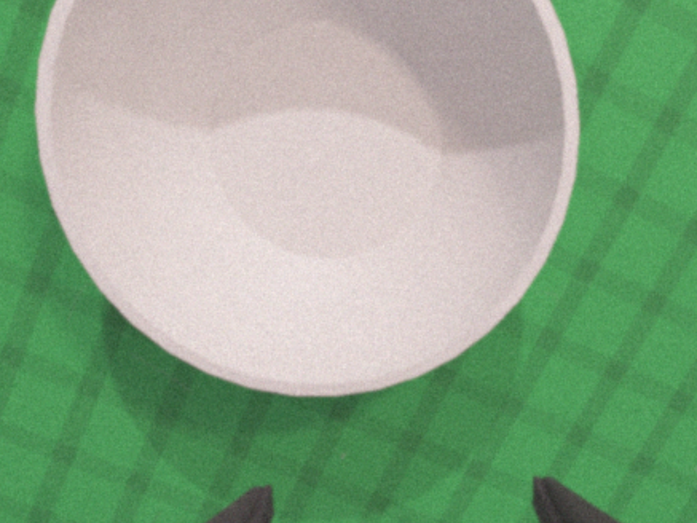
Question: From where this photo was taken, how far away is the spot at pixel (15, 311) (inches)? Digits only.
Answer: 7.6

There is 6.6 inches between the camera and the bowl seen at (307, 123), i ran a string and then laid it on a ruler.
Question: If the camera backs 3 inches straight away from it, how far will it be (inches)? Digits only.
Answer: 9.6

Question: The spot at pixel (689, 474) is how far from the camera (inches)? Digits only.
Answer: 7.2

